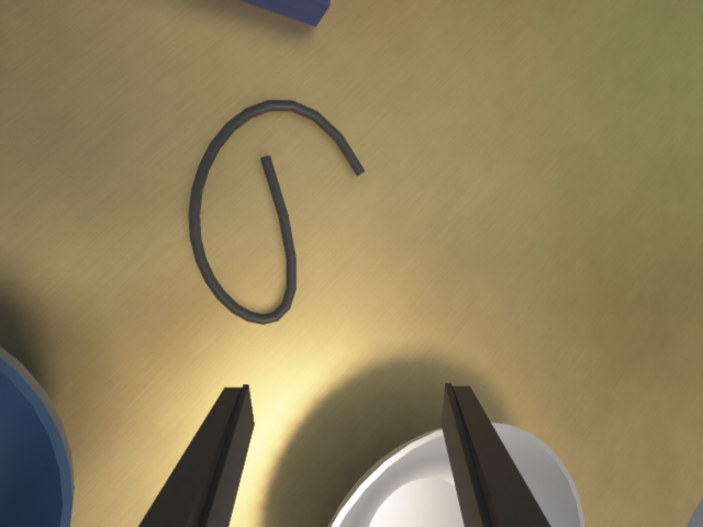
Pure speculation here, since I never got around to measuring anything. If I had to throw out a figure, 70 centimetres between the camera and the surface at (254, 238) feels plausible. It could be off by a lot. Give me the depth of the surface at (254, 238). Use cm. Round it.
about 23 centimetres
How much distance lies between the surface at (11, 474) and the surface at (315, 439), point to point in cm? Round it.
about 14 centimetres
